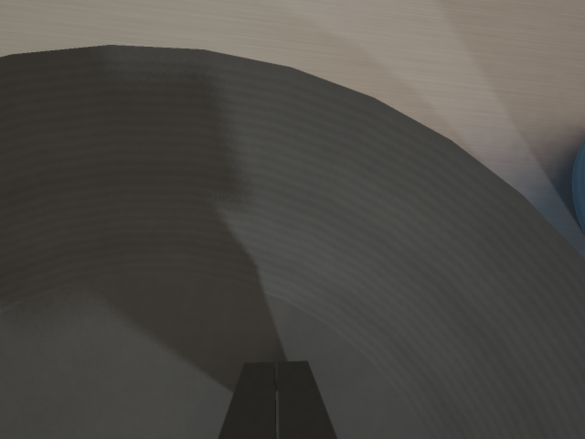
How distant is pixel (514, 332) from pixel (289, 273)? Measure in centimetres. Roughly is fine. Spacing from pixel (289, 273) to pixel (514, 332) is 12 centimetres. 12
